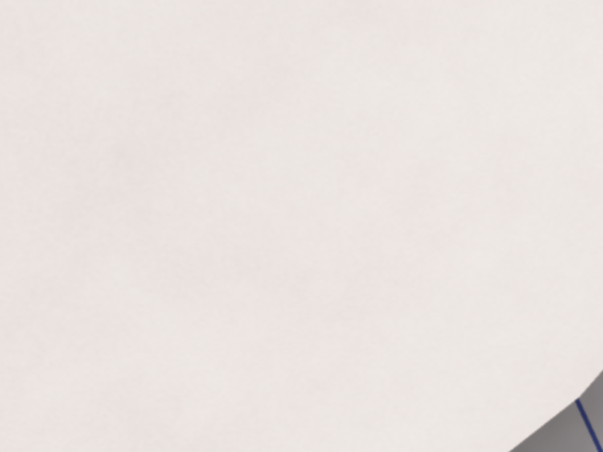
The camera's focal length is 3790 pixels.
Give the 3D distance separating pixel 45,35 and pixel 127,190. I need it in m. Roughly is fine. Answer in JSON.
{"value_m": 0.03}

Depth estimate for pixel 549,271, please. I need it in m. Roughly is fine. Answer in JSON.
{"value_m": 0.46}

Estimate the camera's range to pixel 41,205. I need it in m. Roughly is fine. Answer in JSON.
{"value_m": 0.47}

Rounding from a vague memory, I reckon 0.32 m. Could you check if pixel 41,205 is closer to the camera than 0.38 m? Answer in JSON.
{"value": false}

